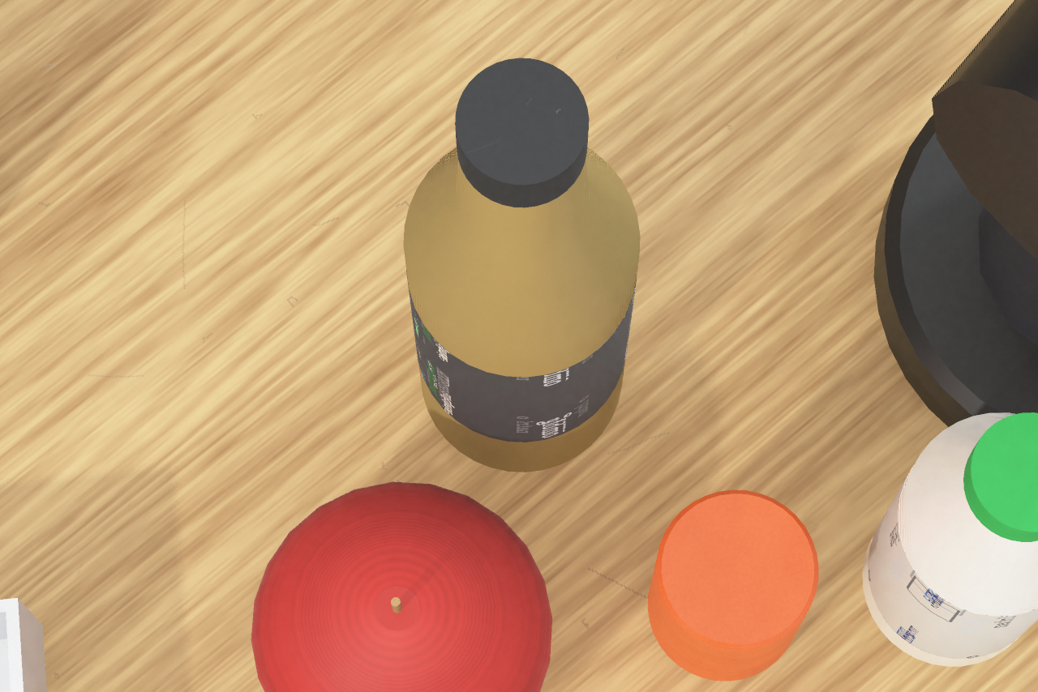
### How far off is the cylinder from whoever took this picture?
Maybe 830mm.

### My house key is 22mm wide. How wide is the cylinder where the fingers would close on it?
About 43mm across.

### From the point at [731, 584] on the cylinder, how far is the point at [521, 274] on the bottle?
My estimate is 136mm.

